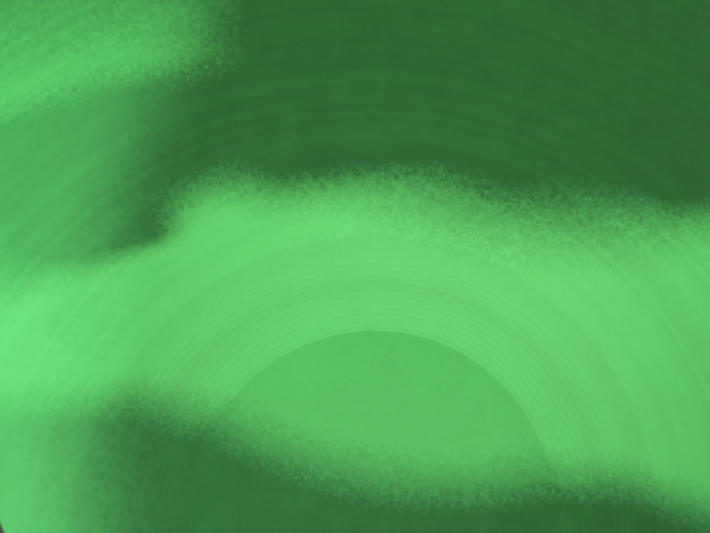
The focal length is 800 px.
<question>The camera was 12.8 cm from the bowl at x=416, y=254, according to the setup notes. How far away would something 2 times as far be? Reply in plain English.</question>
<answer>That comes to 25.6 cm.</answer>
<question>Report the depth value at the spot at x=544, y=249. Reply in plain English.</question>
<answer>Depth: 12.3 cm.</answer>
